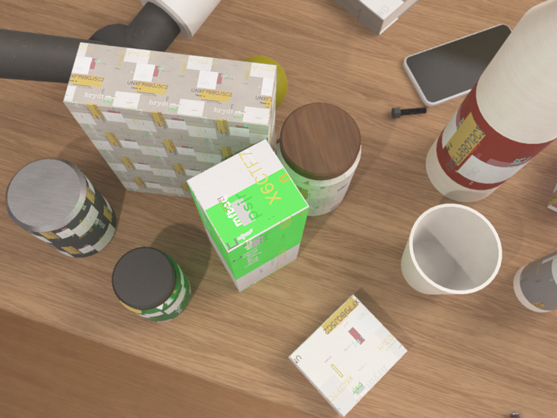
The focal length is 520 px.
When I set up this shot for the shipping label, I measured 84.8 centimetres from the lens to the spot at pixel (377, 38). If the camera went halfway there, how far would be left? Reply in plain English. That comes to 42.4 centimetres.
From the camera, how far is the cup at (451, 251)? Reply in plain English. 72.6 centimetres from the camera.
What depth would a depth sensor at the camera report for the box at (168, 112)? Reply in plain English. 51.3 centimetres.
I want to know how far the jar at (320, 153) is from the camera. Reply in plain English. That's 61.5 centimetres.
